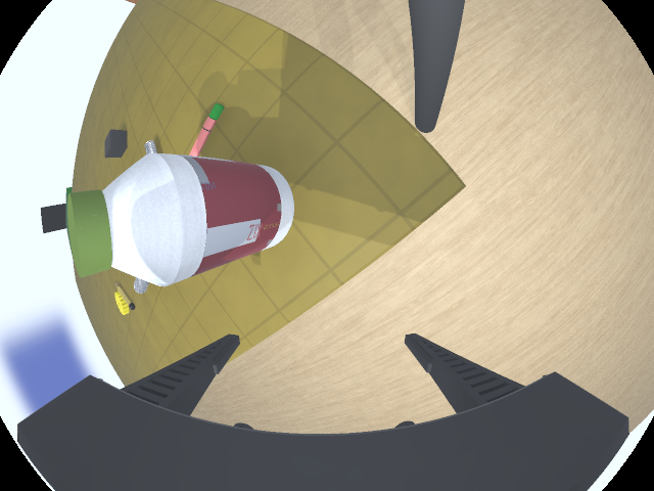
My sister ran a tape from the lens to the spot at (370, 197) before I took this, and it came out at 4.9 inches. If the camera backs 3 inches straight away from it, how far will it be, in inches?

7.9

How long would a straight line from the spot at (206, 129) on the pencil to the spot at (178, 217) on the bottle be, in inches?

5

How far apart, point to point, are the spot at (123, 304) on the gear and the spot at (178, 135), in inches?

13.7

